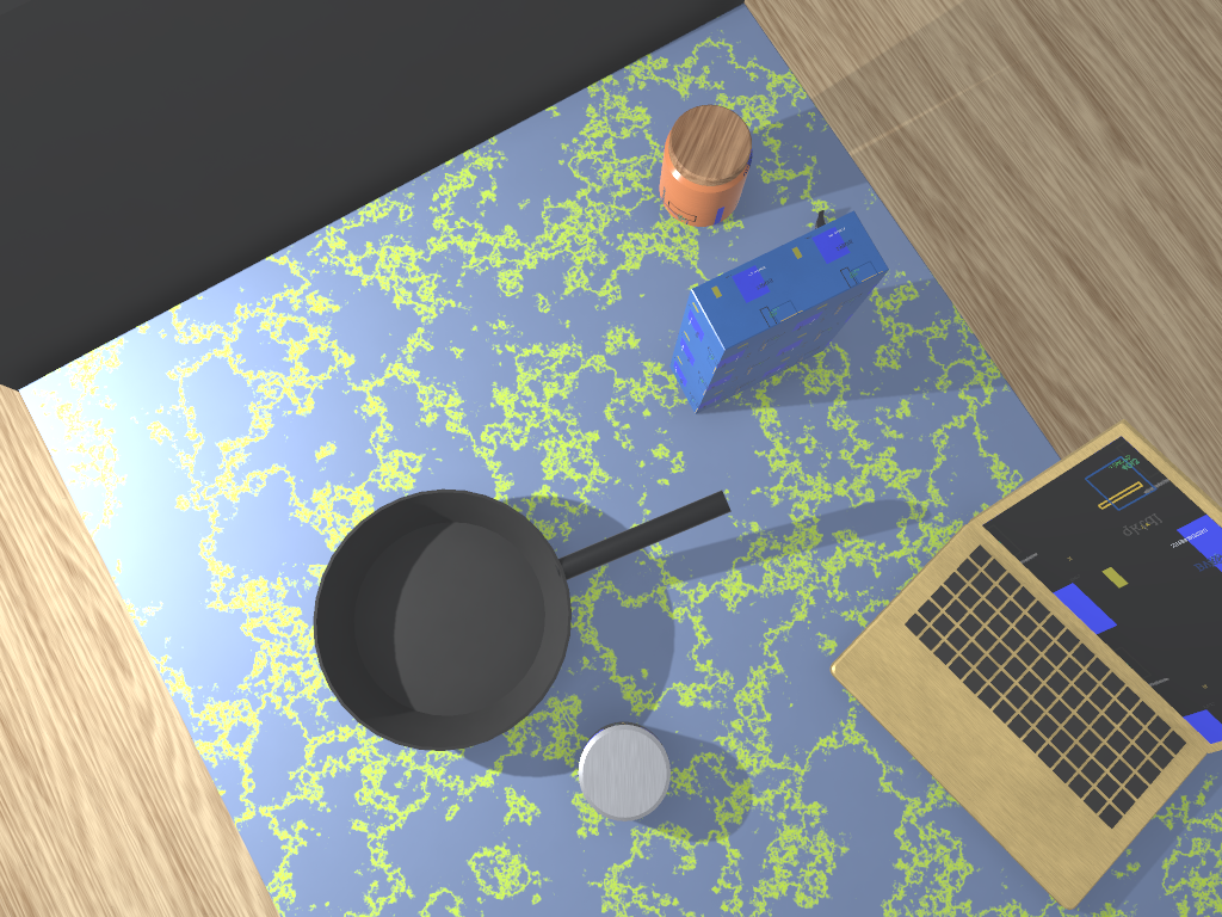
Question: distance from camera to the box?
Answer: Approximately 720 mm.

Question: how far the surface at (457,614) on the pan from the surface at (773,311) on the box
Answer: Roughly 421 mm in a straight line.

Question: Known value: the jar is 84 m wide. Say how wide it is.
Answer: It looks closer to 84 mm, so I'd double-check that 84 m.

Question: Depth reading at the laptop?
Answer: Roughly 876 mm.

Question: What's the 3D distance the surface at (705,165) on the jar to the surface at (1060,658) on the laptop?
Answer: They're about 585 mm apart.

